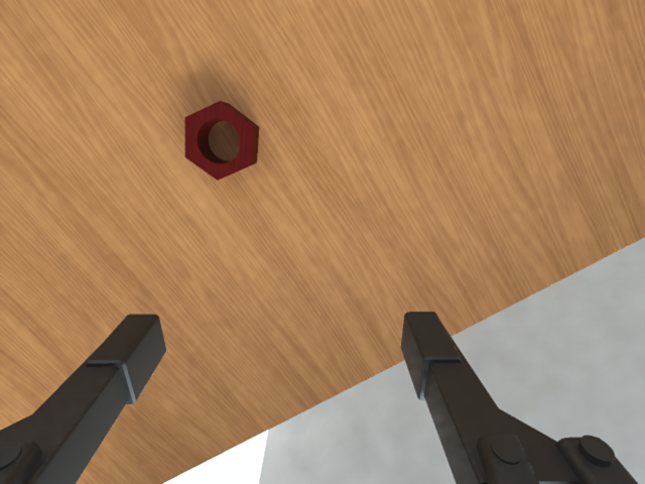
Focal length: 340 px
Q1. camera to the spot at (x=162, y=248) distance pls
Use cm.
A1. I'd say 23.6 cm.

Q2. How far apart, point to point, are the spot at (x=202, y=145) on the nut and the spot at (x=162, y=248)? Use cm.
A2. The distance is about 8.2 cm.

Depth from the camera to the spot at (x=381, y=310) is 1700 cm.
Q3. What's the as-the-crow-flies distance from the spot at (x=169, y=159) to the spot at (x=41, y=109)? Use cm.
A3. Roughly 8.1 cm in a straight line.

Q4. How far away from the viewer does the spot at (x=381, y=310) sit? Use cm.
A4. 1700 cm can't be right. It looks like about 25.1 cm.

